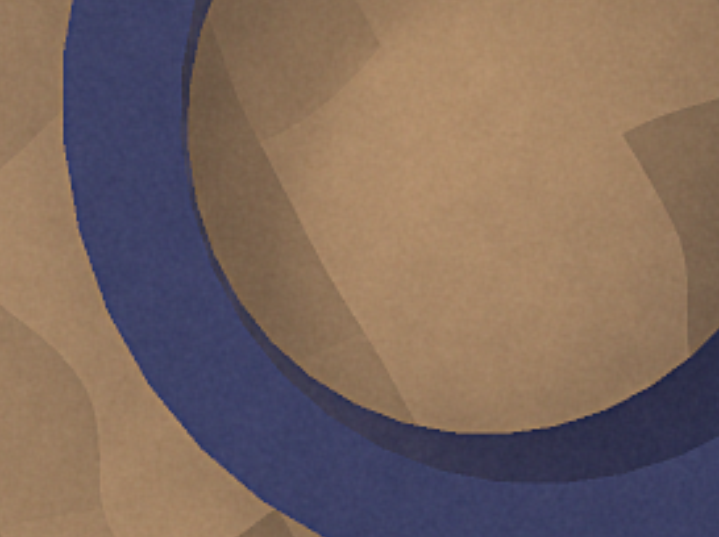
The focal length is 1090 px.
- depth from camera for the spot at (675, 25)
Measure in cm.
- 14 centimetres
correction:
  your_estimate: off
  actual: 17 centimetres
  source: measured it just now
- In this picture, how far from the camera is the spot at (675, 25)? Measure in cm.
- 17 centimetres
